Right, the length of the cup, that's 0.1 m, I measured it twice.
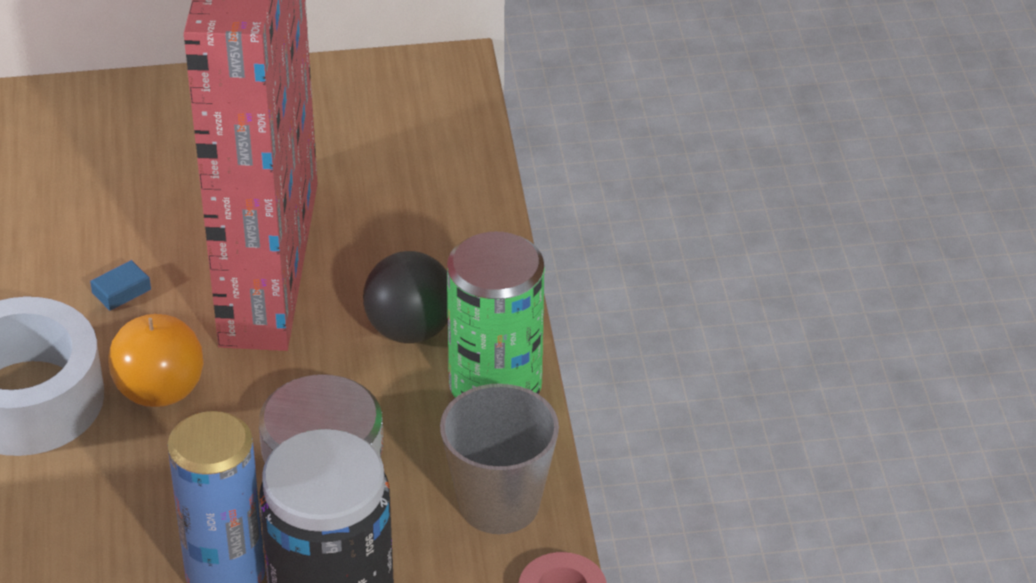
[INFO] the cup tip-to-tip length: 0.1 m
